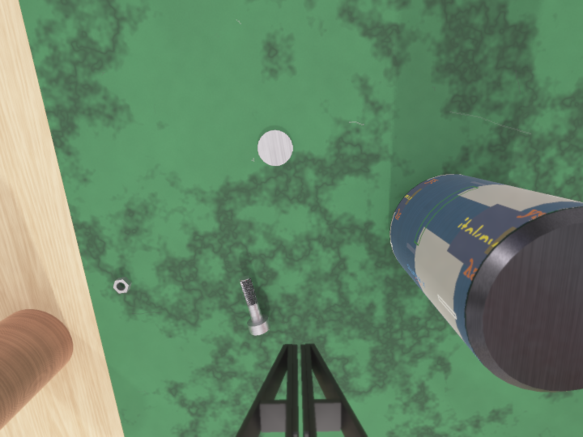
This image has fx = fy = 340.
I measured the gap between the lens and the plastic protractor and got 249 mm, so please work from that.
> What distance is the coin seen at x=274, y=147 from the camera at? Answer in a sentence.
I'd estimate 212 mm.
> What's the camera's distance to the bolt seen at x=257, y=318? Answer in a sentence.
The depth is 230 mm.
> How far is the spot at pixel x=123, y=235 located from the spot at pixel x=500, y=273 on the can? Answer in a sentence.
I get 218 mm.
